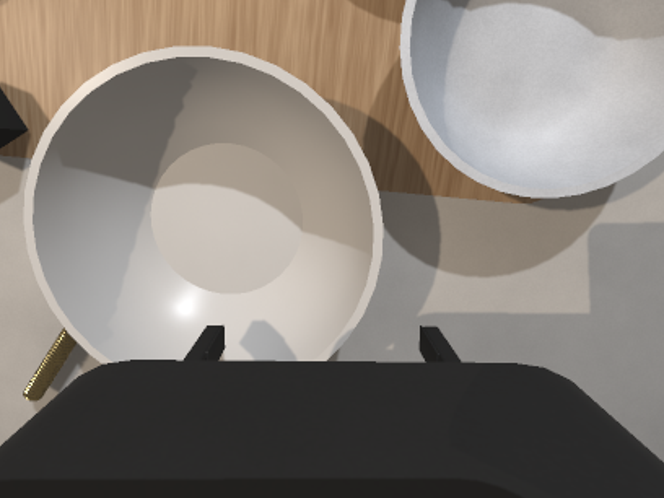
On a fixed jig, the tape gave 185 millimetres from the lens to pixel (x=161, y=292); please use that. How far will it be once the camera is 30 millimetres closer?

That comes to 155 millimetres.

